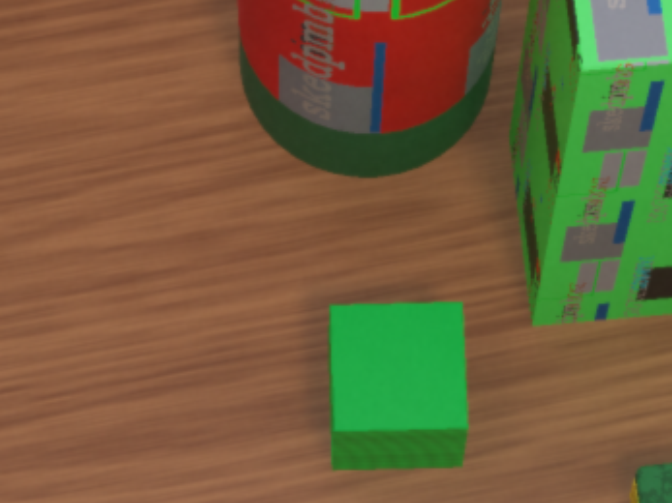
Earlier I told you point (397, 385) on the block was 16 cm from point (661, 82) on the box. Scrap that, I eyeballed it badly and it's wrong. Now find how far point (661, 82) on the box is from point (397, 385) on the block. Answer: 18.1 cm
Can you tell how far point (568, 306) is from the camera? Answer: 124.3 cm
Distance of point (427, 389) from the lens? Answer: 120.5 cm
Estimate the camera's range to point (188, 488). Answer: 123.8 cm
